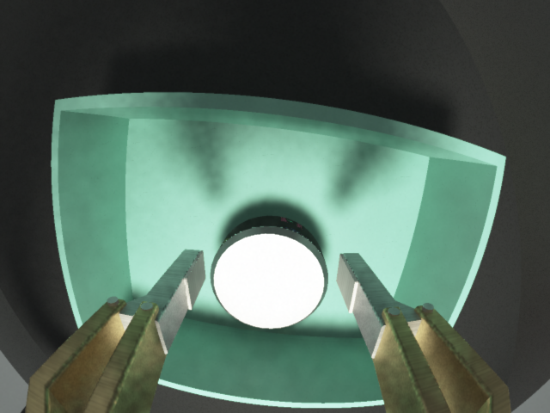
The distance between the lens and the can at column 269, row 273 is 169 mm.
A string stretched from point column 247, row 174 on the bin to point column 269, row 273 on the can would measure 74 mm.
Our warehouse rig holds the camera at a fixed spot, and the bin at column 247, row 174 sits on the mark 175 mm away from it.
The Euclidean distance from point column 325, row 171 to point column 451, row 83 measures 133 mm.
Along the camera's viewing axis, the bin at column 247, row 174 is 175 mm out.
